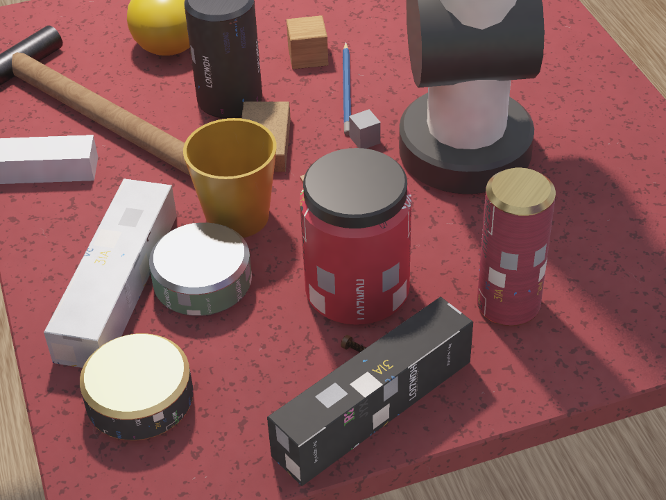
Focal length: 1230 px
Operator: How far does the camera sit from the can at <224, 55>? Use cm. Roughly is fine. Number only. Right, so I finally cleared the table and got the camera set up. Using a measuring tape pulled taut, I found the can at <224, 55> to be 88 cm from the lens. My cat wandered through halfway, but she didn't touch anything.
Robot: 88
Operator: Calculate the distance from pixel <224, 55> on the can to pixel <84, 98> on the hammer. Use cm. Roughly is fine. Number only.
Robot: 12
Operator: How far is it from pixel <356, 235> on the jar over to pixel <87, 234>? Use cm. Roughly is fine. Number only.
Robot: 22
